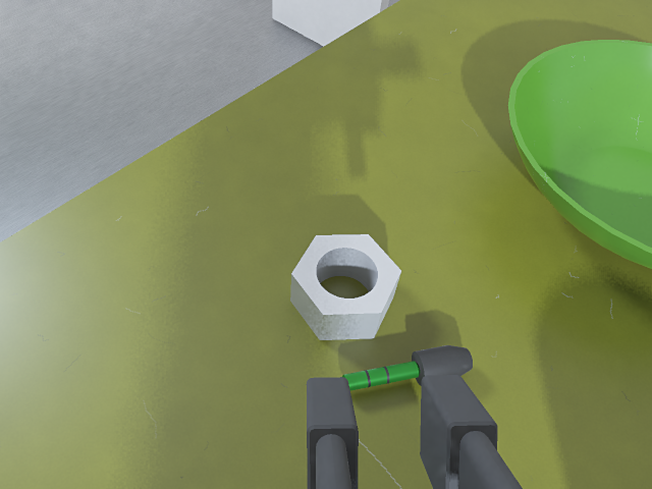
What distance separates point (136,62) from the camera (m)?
1.36 m
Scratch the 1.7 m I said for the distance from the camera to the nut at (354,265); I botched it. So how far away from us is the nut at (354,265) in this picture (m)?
0.24 m
